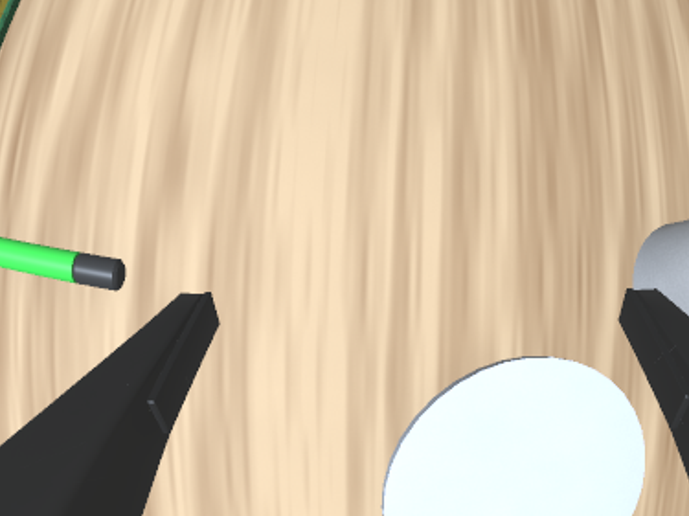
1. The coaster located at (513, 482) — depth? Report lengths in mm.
145
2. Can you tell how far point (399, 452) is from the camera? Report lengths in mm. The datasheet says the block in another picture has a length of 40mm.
144
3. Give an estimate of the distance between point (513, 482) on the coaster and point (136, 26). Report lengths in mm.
194
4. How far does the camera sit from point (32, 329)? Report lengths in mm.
143
